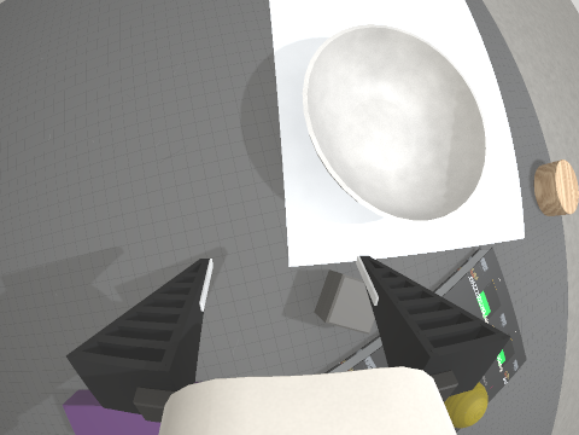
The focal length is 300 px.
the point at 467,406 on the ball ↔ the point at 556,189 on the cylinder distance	0.23 metres.
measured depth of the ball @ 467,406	0.17 metres.
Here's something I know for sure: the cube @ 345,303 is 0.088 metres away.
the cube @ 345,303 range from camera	0.088 metres.
